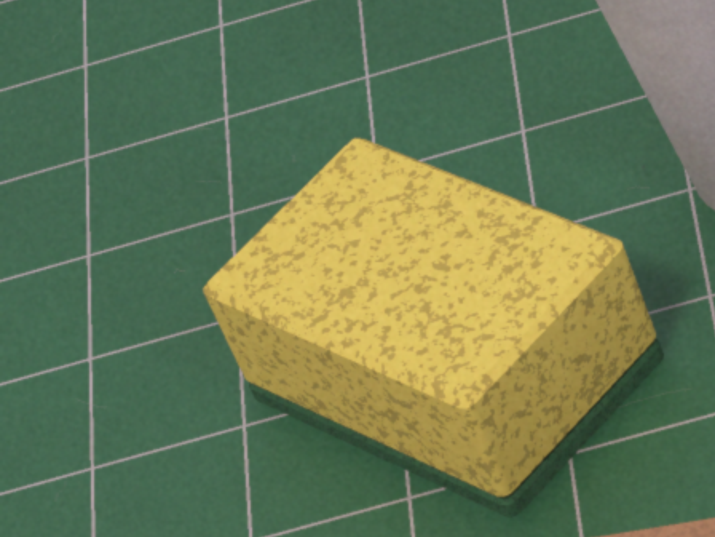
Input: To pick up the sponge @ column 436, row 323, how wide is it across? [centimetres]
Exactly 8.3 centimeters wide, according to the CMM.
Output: 8.3 centimeters
